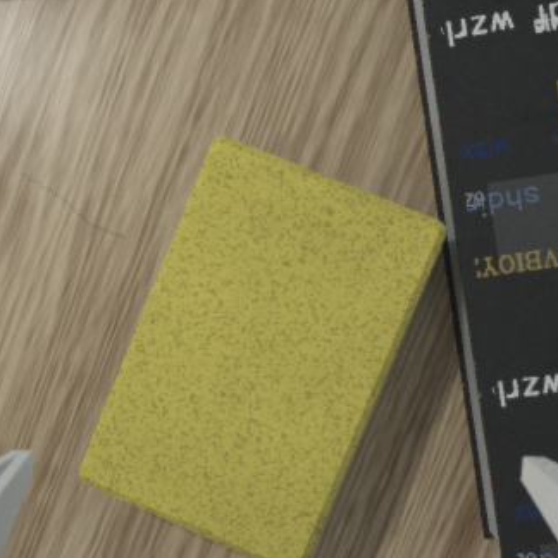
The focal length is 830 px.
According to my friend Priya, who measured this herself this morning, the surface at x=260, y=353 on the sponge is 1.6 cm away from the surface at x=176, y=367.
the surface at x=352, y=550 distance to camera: 17.6 cm
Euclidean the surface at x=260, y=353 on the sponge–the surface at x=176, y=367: 1.6 cm
